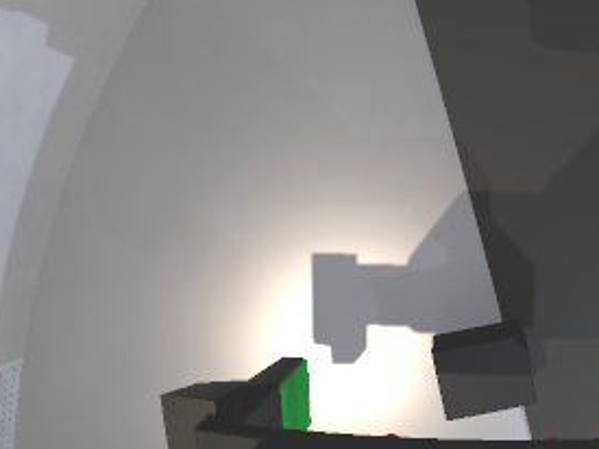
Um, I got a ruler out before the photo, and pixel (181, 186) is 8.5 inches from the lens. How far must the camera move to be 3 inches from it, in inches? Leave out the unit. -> 5.5
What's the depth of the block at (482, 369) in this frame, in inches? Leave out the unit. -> 6
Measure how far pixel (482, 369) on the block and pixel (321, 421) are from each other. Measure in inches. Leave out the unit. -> 3.1
